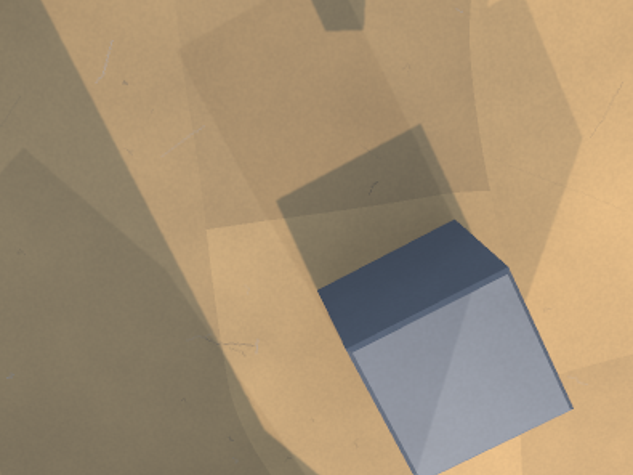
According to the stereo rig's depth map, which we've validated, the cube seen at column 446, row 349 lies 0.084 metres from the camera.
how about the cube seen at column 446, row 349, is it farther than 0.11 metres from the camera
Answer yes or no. no
